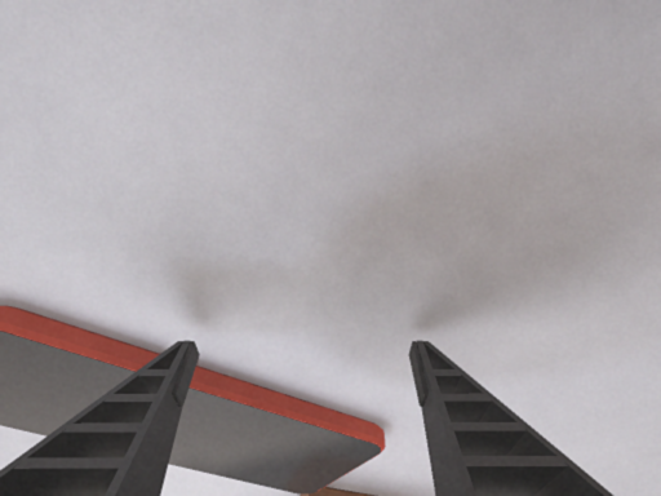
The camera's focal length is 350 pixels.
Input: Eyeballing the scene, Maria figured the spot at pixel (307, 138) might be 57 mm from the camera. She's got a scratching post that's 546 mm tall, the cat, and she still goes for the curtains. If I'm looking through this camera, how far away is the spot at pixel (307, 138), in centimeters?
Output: 7.1 centimeters.
